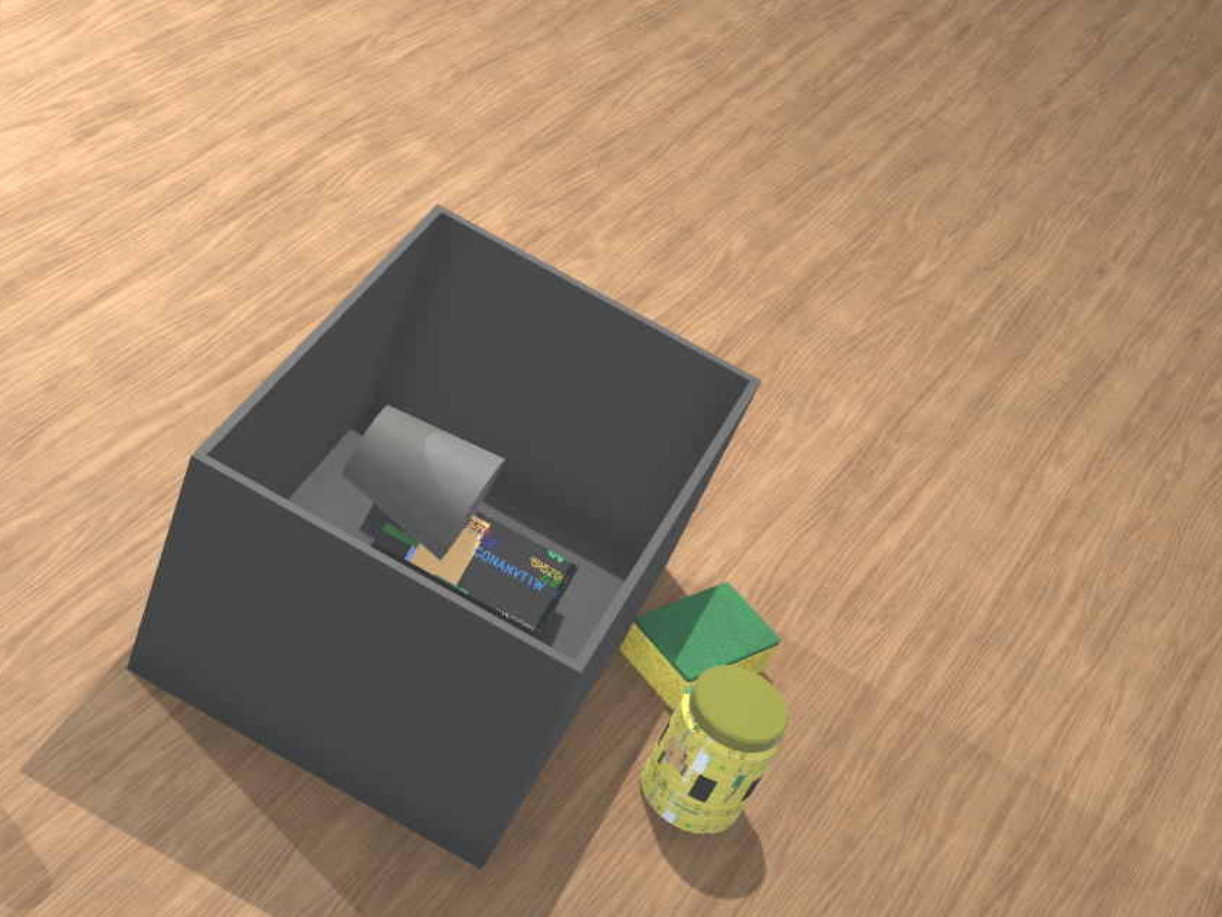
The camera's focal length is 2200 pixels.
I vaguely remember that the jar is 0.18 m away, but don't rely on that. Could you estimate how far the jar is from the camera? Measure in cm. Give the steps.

Real size ≈ 13.1 cm
Endpoints: (674, 823), (757, 673)
Size in the image = √((757 − 674)² + (823 − 673)²) = 171 px
Depth = focal length × real size / size in the image = 2200 × 13.1 / 171 = 168.5 cm
